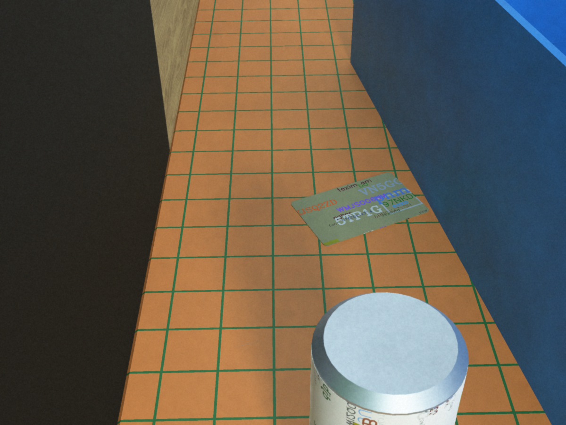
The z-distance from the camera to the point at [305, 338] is 414 millimetres.
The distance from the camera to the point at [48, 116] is 752 millimetres.
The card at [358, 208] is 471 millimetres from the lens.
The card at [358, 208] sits 471 millimetres from the camera.
